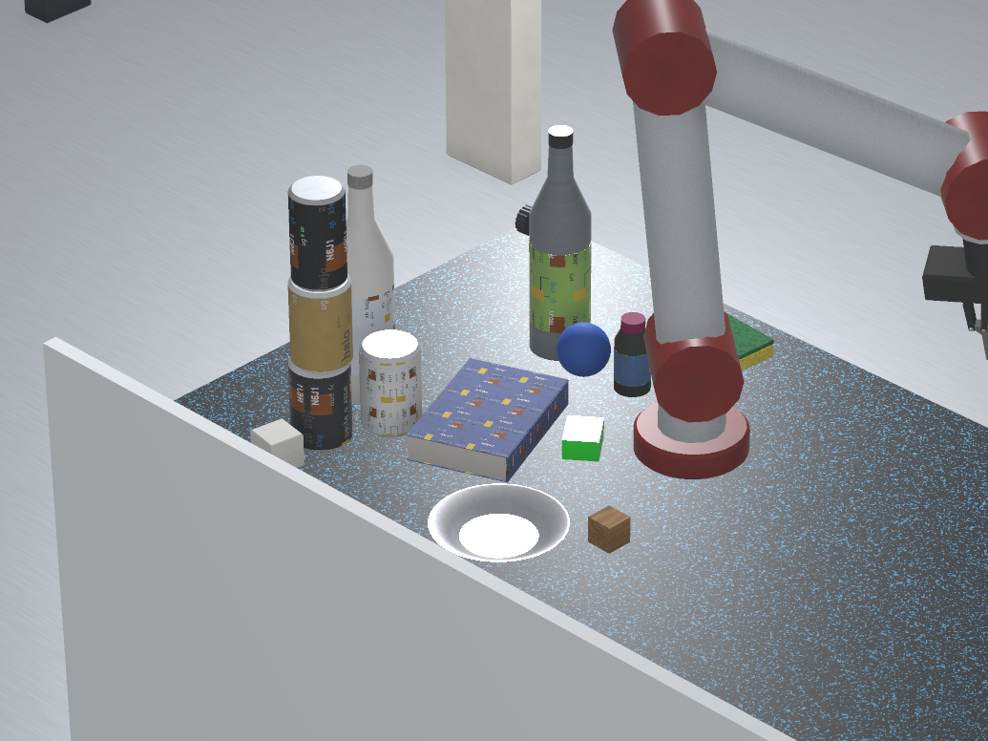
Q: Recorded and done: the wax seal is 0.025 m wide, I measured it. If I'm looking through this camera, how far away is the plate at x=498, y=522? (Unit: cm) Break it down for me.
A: Physical span ≈ 16.2 cm
Endpoints: (428, 523), (569, 523)
Apparent span = 569 - 428 = 141 px
Focal length ≈ 4160 px
Depth = focal length · physical span / apparent span = 4160 · 16.2 / 141 = 478.0 cm
